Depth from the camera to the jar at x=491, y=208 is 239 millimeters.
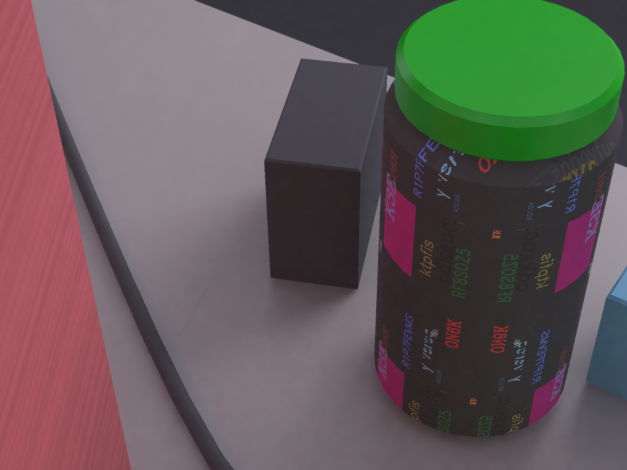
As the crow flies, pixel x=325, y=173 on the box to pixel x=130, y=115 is 121 millimeters.
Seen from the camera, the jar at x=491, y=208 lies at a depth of 239 millimeters.
